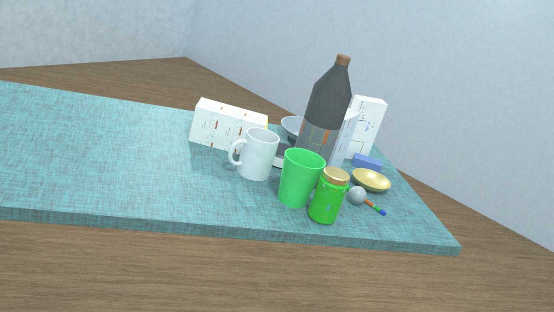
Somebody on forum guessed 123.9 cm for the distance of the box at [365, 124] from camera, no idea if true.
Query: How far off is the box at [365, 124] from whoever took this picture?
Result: Approximately 135.8 cm
